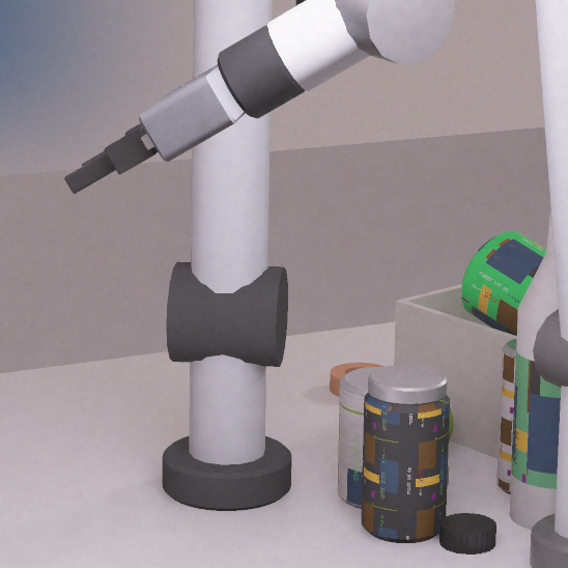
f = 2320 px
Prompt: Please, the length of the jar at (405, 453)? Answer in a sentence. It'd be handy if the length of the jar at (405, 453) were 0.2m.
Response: Along its longest axis, the jar at (405, 453) measures 0.15m.

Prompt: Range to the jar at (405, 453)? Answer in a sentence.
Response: Measured from the camera, the jar at (405, 453) is 1.92m away.

